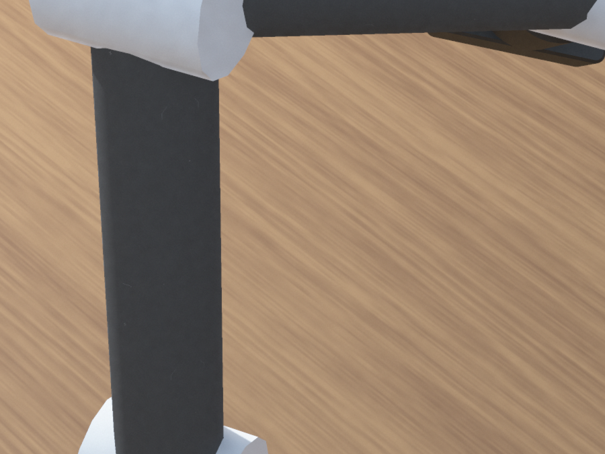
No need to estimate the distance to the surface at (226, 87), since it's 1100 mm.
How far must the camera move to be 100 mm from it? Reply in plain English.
Going by the figure you gave, it's 1000 mm.
